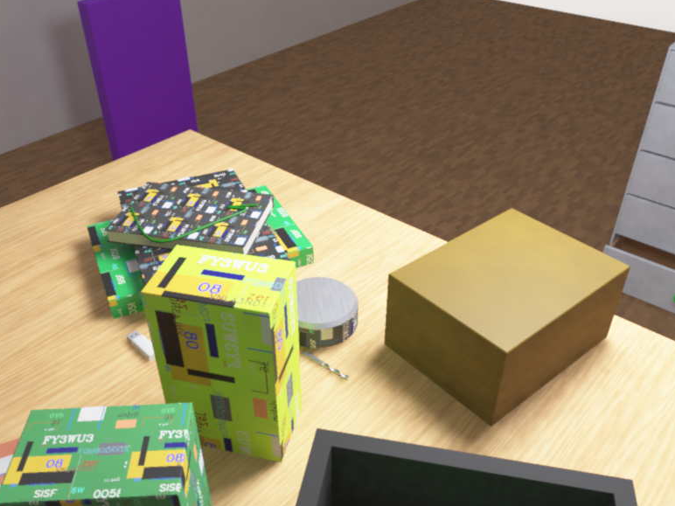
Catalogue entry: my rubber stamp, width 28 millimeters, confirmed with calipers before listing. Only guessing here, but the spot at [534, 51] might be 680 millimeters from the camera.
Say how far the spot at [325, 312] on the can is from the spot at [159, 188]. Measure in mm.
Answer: 302
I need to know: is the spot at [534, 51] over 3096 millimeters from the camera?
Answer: yes
